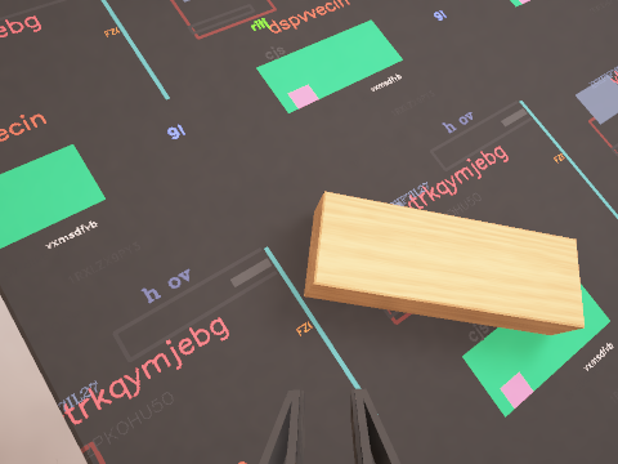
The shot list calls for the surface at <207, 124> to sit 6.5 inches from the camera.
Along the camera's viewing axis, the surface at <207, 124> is 9.3 inches out.
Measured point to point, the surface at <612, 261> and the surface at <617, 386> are 2.6 inches apart.
